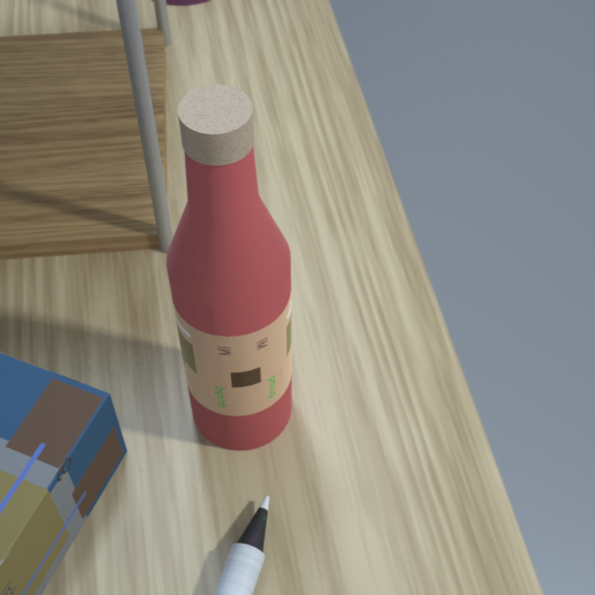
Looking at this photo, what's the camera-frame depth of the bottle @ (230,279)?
414 millimeters
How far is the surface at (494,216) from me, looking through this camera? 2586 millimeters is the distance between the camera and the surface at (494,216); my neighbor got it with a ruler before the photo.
2586 millimeters
